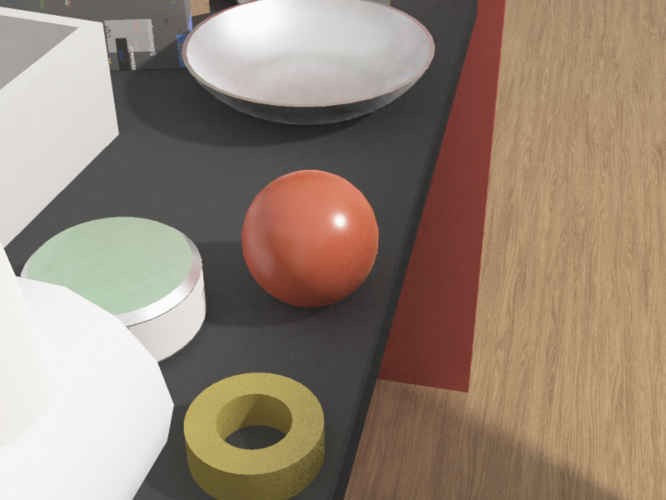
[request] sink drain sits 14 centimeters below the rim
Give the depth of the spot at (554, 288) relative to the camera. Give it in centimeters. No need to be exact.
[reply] 159
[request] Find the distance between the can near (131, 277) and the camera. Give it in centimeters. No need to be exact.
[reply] 49
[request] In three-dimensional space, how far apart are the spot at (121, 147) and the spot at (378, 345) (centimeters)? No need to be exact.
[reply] 23
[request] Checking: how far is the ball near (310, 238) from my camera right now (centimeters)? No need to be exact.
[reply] 49
